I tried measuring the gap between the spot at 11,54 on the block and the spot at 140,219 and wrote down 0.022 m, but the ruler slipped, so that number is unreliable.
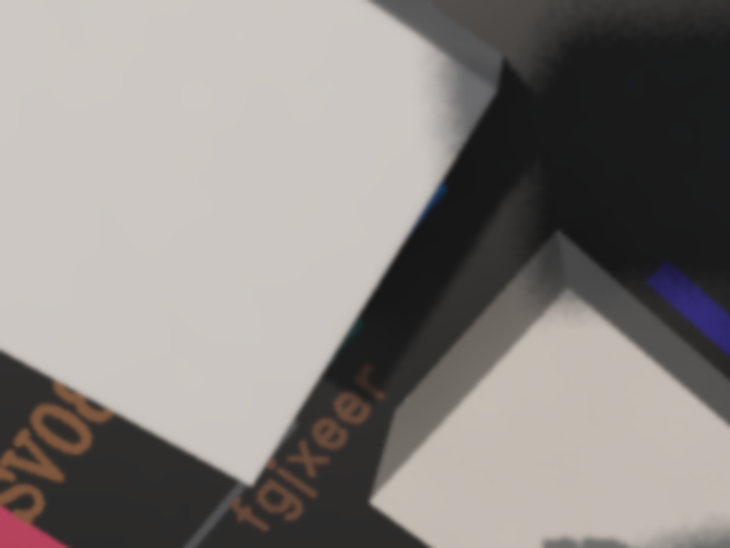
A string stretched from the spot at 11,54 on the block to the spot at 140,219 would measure 0.019 m.
